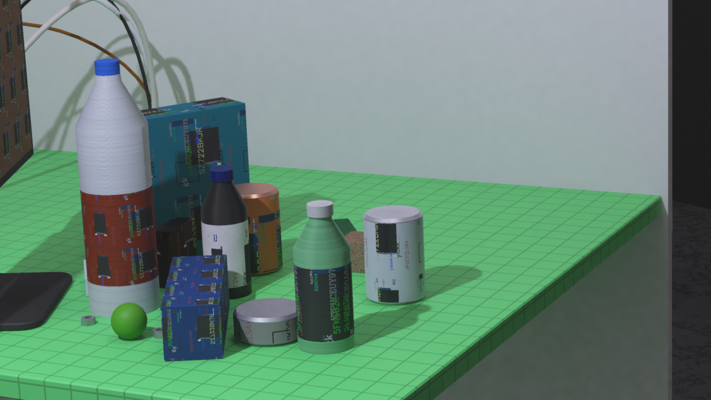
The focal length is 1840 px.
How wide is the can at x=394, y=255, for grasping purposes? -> roughly 0.07 m
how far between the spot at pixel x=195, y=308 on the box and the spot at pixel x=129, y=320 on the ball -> Looks like 0.12 m.
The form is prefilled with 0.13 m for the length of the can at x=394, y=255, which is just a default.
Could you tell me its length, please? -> around 0.12 m
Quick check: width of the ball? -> Somewhere near 0.04 m.
